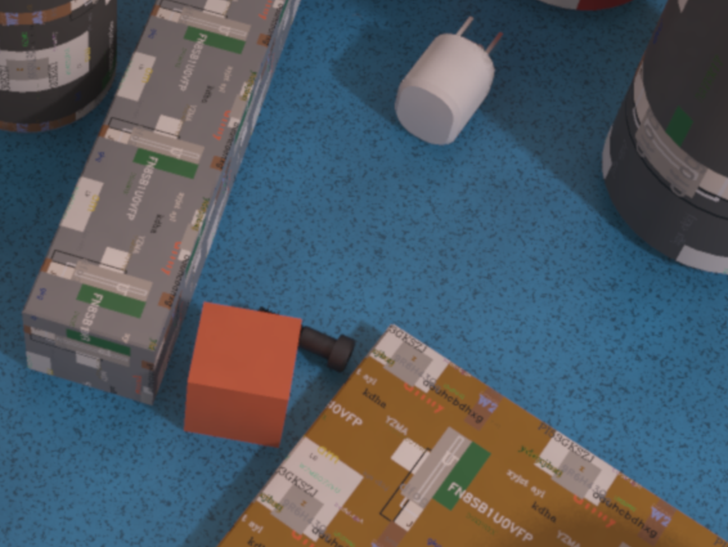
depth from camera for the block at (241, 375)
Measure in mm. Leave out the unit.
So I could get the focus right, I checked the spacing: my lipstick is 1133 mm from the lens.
501
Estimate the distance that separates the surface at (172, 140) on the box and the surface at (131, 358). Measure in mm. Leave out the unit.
79
